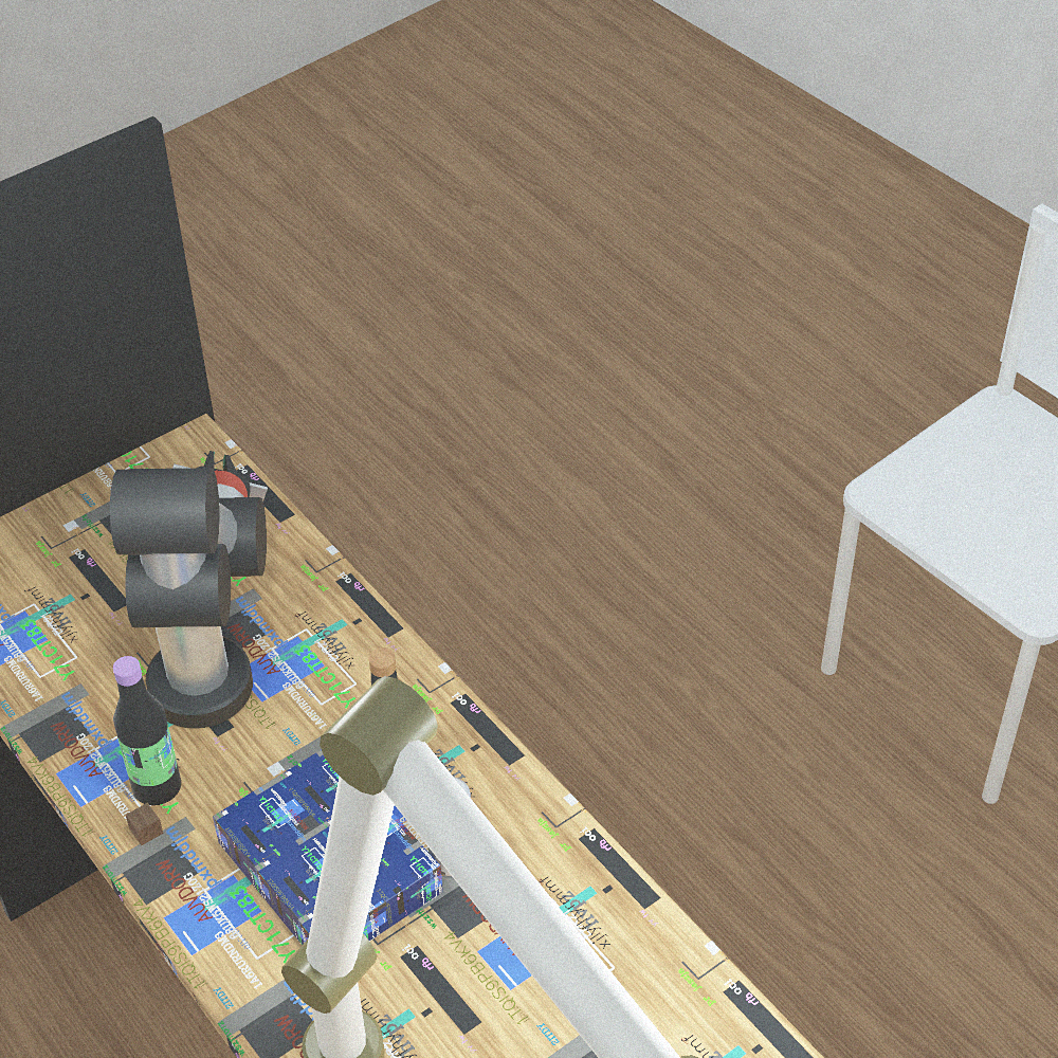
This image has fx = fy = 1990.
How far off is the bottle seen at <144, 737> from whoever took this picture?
Roughly 2.31 m from the viewpoint.
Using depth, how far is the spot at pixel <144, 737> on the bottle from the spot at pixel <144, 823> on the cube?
Just about 0.12 m.
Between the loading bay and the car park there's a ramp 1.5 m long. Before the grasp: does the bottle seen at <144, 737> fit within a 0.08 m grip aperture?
Yes
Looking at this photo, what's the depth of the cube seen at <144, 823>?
That's 2.36 m.
